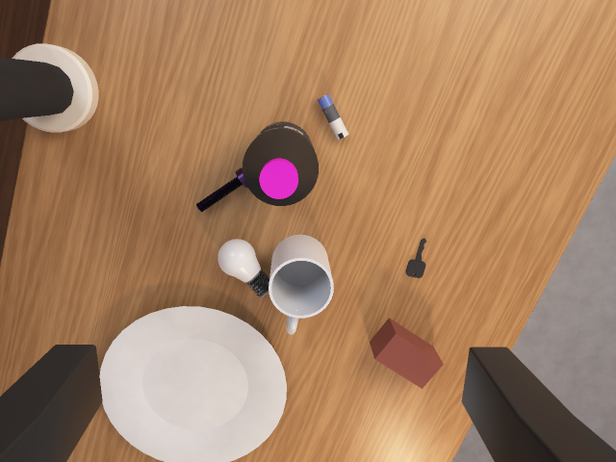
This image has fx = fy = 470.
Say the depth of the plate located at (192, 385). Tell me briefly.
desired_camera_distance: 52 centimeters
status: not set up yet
Roughly 61.3 centimeters from the viewpoint.
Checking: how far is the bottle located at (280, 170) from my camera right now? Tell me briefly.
35.7 centimeters or so.
